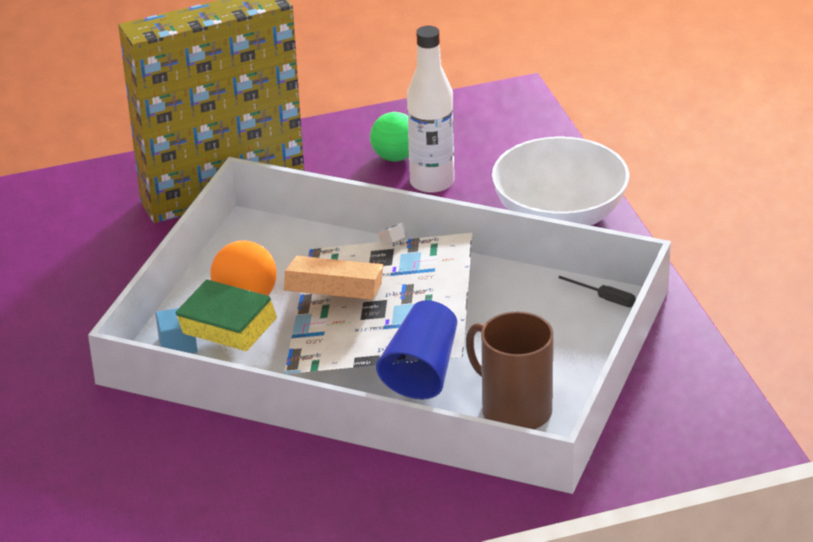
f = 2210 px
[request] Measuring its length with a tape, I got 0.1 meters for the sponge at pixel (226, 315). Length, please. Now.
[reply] 0.1 meters.
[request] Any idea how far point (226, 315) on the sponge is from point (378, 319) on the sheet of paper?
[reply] About 0.17 meters.
